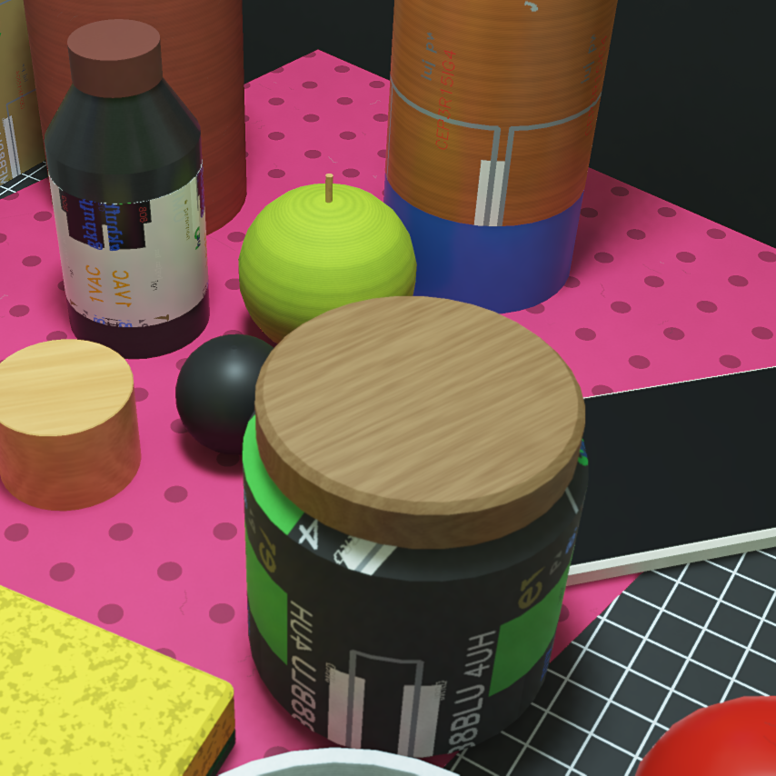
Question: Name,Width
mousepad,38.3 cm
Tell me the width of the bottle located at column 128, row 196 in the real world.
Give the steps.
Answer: Depth ≈ 43.7 cm
Opposite edges: (52, 193), (203, 184)
Apparent span = √((203 - 52)² + (193 - 184)²) = 151 px
Focal length ≈ 1280 px
True span = depth × apparent span / focal length = 43.7 × 151 / 1280 = 5.2 cm
